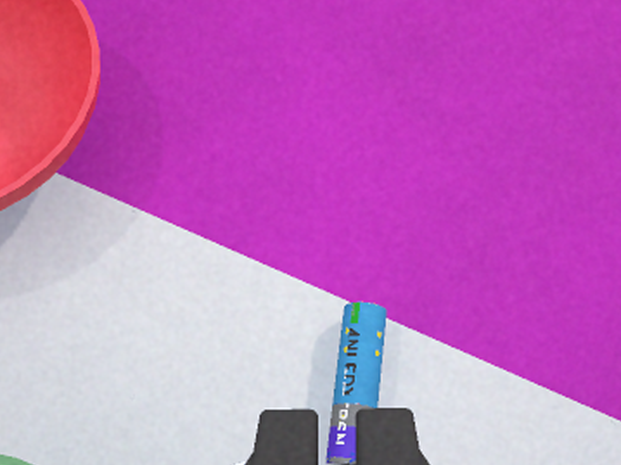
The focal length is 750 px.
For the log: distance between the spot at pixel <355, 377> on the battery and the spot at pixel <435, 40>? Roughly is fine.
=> 19 centimetres.
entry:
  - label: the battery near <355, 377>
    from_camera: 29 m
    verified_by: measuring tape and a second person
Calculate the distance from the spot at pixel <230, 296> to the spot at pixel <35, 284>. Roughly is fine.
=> 8 centimetres.
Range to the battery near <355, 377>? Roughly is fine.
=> I think there's been a mix-up: it looks like 29 centimetres, not 29 m.
